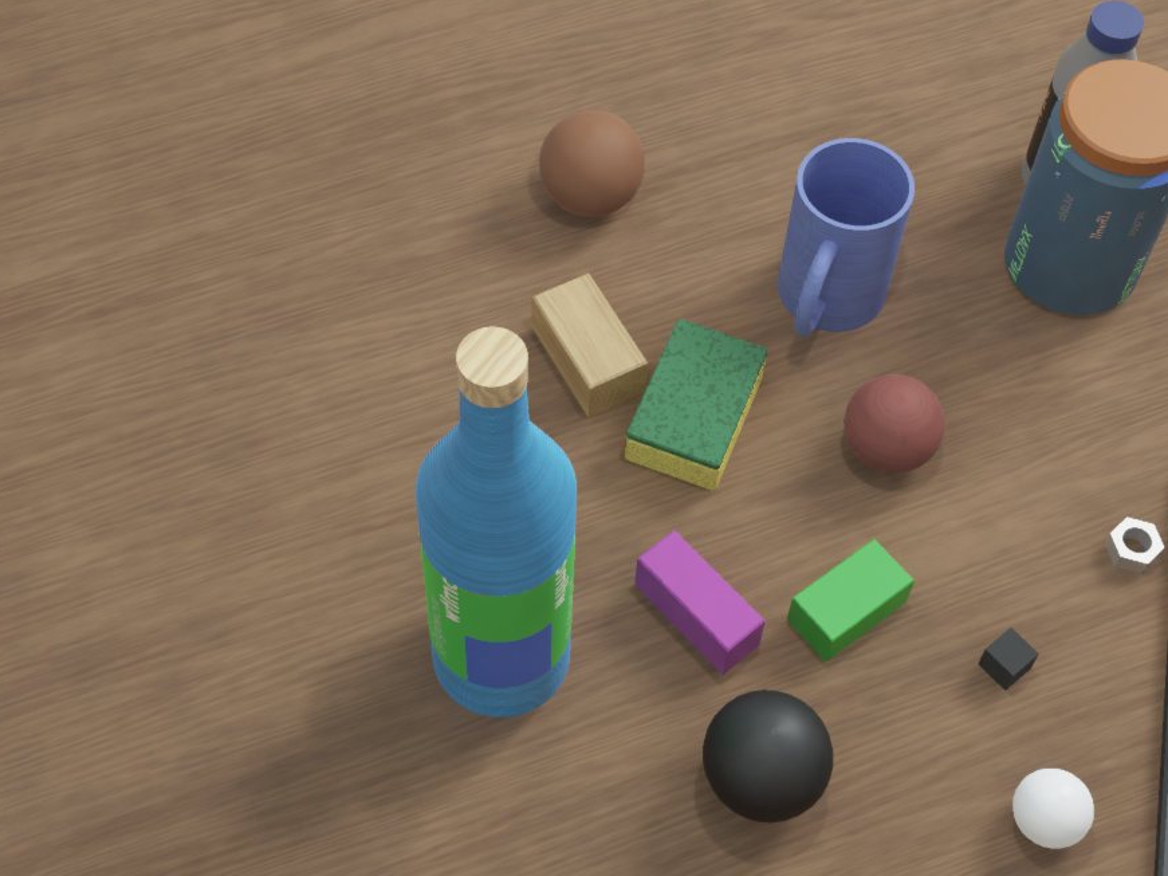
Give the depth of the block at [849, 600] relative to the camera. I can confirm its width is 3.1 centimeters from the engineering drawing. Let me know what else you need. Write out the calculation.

Actual size = 3.1 cm (as stated)
Opposite edges: (829, 572), (871, 627)
Size in pixels = √((871 - 829)² + (627 - 572)²) = 69 px
Focal length ≈ 1900 px
Depth = focal length · actual size / size in pixels = 1900 · 3.1 / 69 = 85.4 cm
